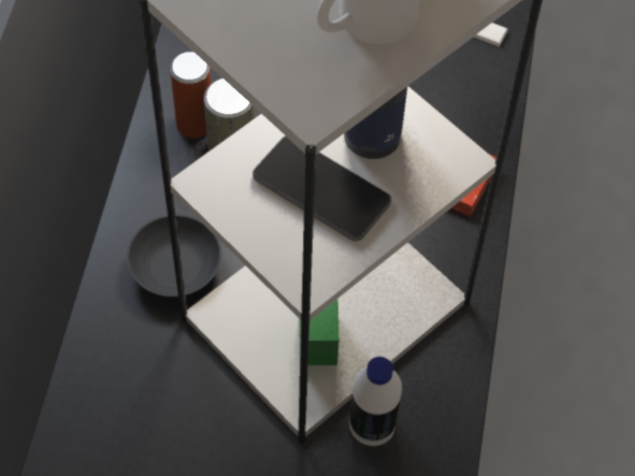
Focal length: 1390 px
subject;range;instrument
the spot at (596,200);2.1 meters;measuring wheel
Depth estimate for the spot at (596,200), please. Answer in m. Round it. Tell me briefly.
The depth is 2.1 meters.
